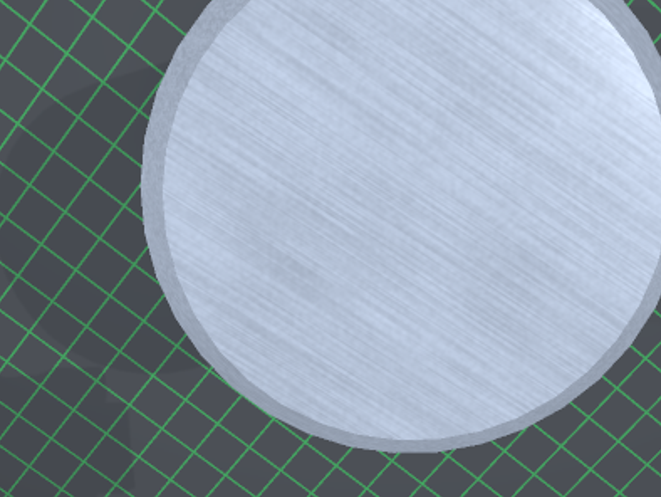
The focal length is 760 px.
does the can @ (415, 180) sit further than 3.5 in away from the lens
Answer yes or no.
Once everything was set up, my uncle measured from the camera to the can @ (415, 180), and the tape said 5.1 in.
yes
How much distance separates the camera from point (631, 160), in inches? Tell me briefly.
5 in from the camera.
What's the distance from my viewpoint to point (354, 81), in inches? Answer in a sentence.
It's 5 in away.
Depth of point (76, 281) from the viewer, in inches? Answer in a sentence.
The depth is 11.3 in.
